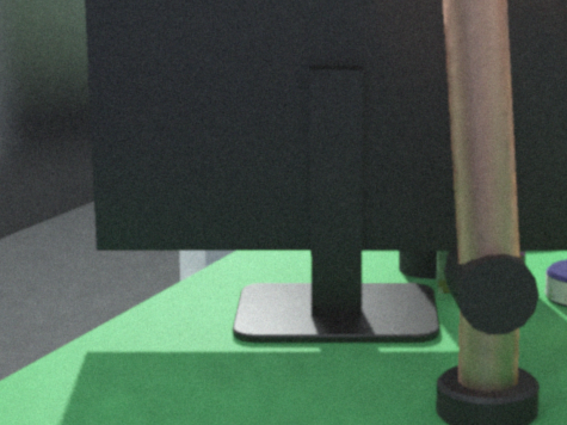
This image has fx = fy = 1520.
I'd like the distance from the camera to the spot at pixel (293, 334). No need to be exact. about 1.6 m
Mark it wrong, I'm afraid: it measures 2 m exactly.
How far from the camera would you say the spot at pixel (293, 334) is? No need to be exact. 2 m
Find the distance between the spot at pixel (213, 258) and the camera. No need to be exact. about 3.7 m
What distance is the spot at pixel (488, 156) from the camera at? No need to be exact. about 1.6 m
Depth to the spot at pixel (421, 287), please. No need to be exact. about 2.2 m
